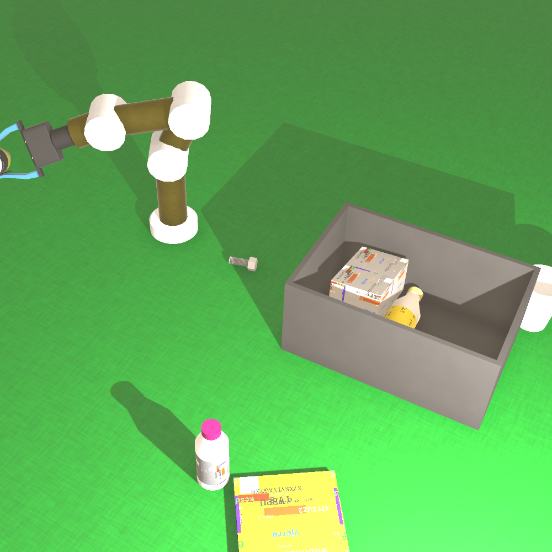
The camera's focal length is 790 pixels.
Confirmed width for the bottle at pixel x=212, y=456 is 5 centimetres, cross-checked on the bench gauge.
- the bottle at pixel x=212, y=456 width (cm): 5
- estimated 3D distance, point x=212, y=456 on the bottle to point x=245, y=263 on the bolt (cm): 52.1
